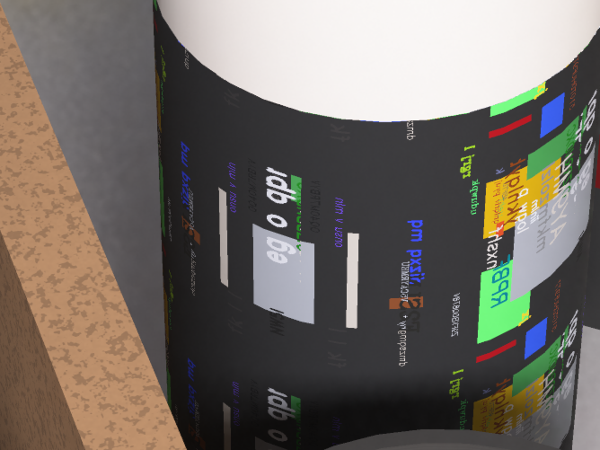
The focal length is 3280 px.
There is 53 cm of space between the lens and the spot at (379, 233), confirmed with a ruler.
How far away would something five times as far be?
That comes to 265 cm.
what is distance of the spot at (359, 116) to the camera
That's 51.3 cm.
